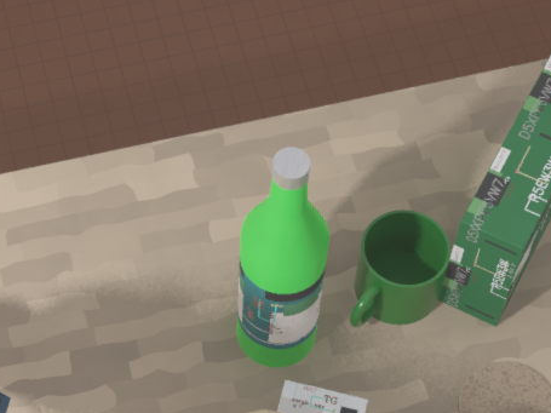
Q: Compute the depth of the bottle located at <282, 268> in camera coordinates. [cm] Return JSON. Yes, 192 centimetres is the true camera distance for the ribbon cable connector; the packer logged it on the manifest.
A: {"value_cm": 133}
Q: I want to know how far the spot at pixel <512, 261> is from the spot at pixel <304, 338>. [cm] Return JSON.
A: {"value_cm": 20}
